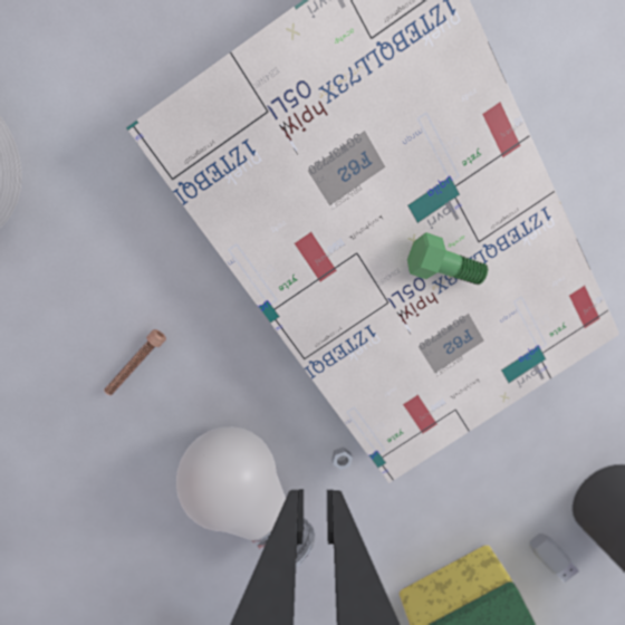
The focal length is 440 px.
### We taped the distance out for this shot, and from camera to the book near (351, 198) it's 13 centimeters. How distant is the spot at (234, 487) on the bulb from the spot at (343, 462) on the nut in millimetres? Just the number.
53

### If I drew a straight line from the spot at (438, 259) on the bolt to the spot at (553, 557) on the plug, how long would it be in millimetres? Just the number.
160

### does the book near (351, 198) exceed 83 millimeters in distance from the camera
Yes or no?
Yes

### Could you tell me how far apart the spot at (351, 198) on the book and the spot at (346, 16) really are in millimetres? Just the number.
47

